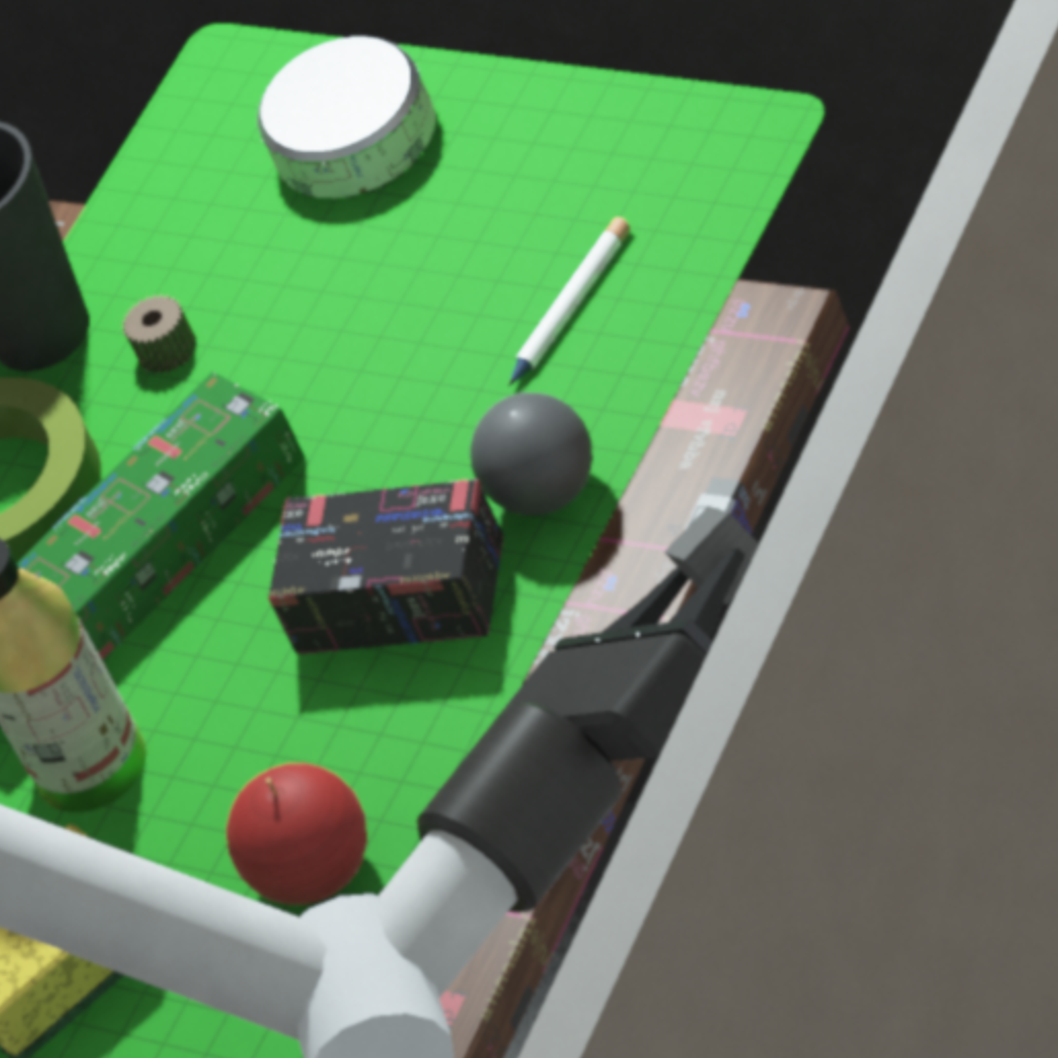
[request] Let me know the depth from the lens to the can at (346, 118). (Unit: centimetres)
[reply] Approximately 270 centimeters.
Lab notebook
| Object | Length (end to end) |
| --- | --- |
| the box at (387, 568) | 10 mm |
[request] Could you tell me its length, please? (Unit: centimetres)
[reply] It looks closer to 10 centimeters, so I'd double-check that 10 mm.
